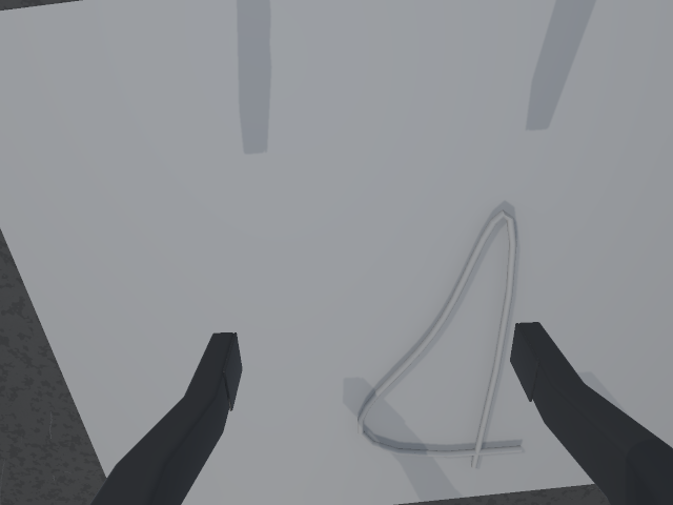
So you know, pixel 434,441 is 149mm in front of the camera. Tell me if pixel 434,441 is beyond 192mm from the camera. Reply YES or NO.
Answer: NO
